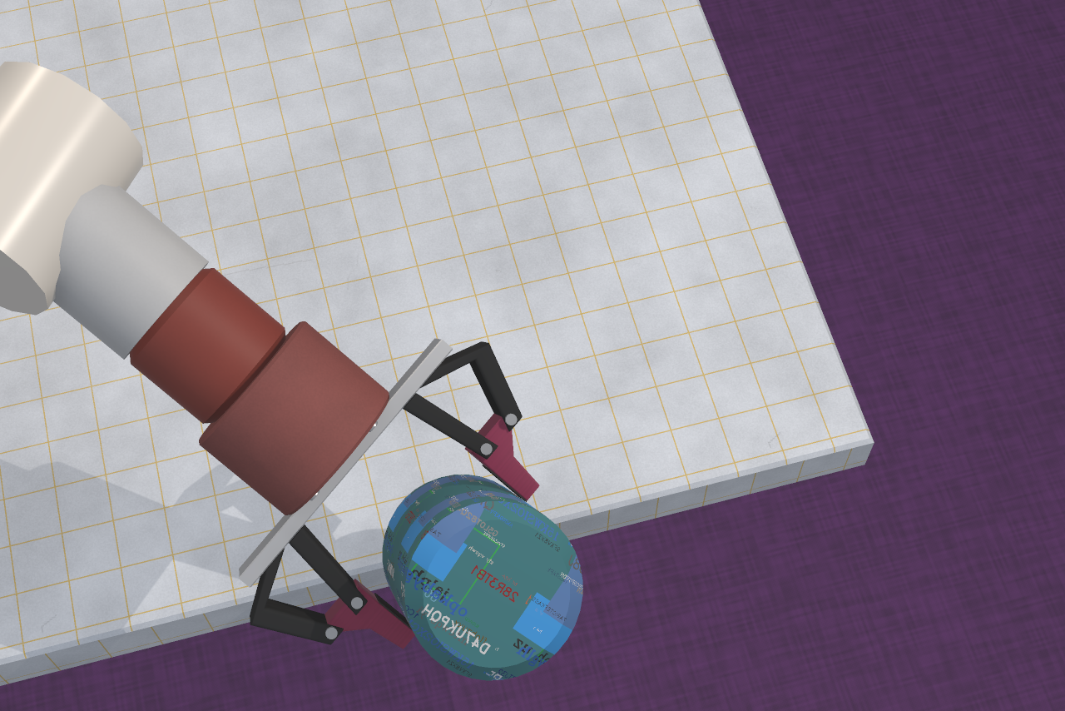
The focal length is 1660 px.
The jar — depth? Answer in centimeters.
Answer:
The depth is 60.2 centimetres.
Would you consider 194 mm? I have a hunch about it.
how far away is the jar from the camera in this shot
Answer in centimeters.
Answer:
I'd say 60.2 centimetres.
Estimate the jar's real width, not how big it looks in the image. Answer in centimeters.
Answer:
Probably around 6.5 centimetres.
